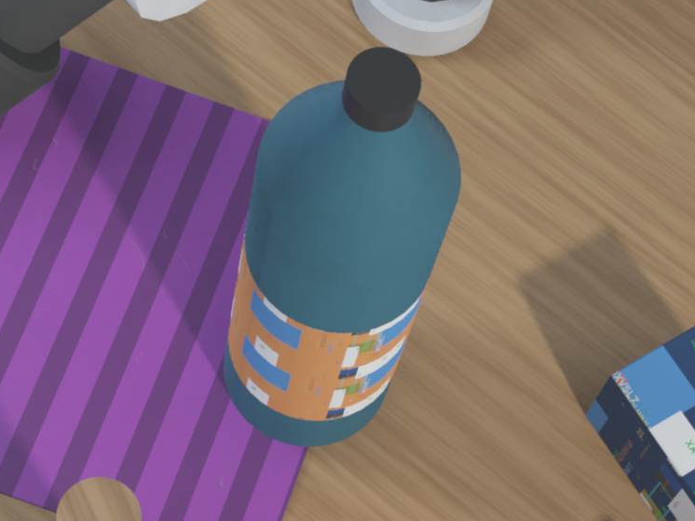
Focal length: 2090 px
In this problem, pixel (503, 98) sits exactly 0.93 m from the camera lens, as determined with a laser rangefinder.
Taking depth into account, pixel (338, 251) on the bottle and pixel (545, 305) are 0.23 m apart.
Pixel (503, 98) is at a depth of 0.93 m.
